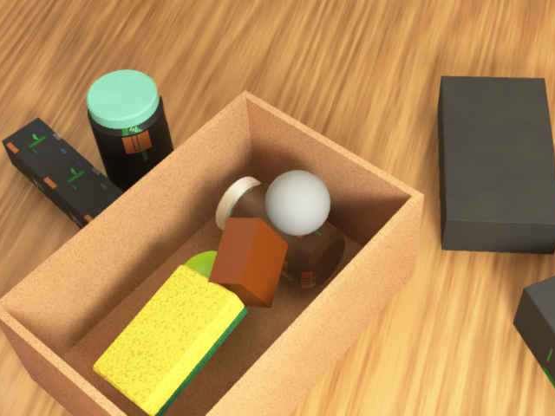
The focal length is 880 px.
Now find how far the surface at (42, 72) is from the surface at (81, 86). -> Straight line: 0.054m.
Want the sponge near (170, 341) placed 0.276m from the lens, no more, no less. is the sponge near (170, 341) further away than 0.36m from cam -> Yes.
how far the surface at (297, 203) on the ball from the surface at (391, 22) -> roughly 0.389m
